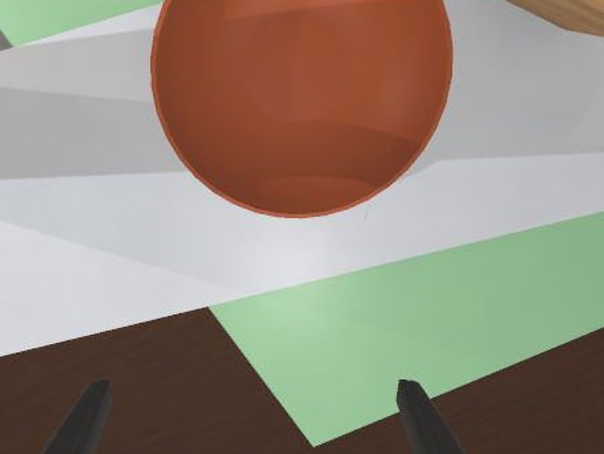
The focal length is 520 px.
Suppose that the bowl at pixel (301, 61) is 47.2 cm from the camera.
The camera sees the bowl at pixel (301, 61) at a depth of 47.2 cm.
